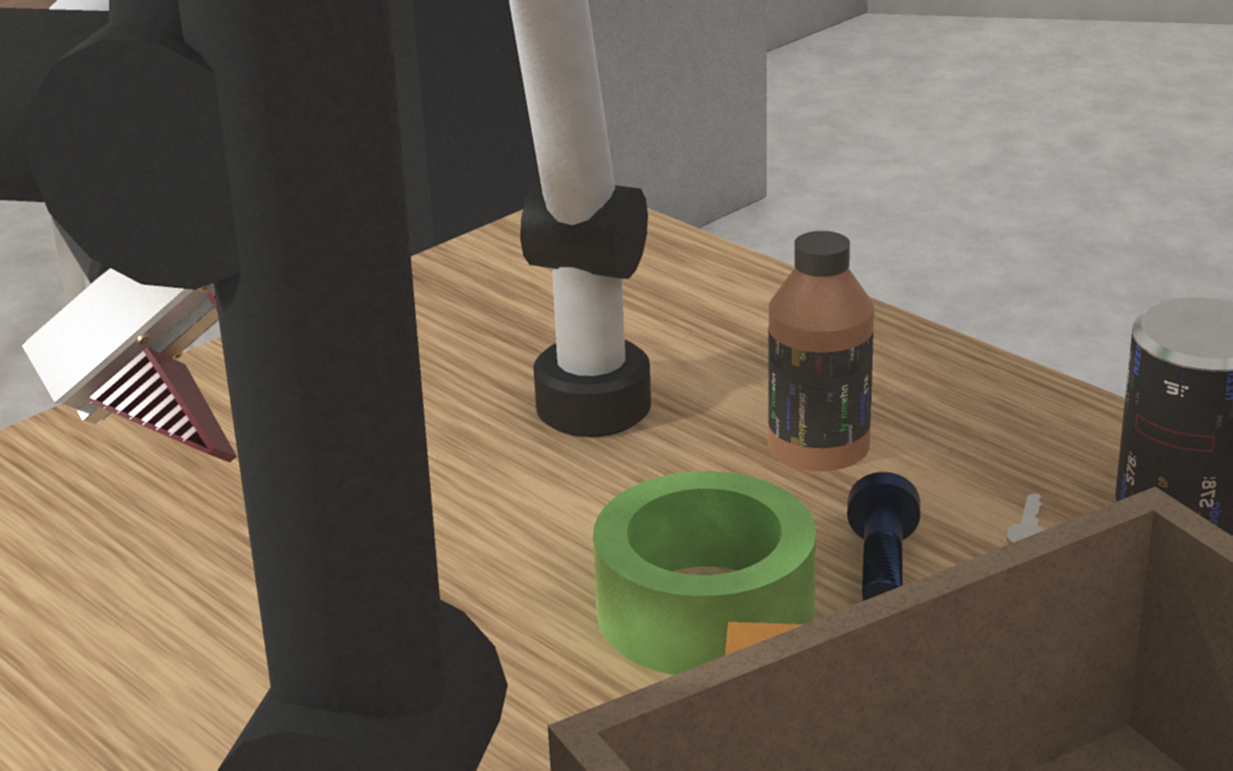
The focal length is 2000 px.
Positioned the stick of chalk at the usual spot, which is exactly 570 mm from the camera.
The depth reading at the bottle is 1080 mm.
